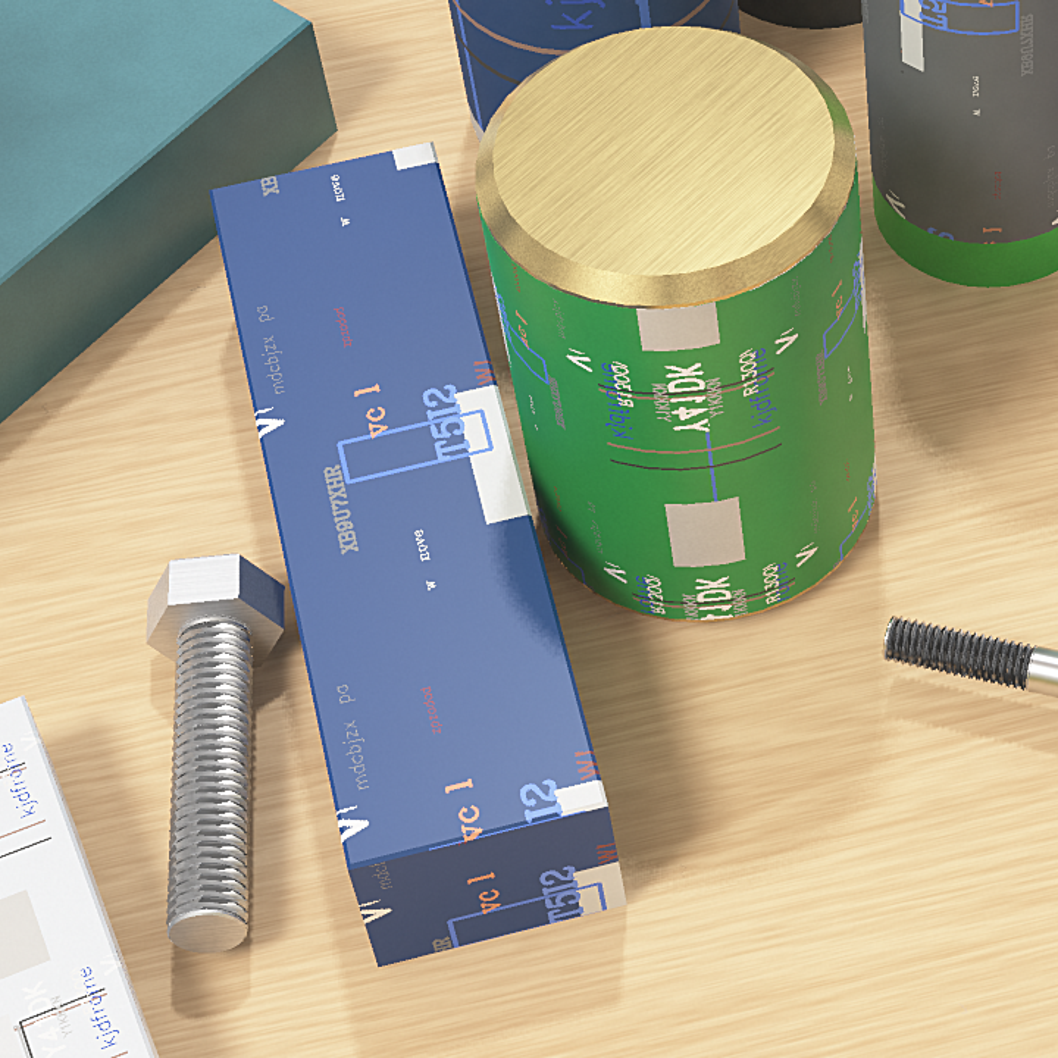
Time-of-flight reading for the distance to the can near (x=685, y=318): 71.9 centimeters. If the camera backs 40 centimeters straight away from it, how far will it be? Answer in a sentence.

It works out to 111.9 centimeters.

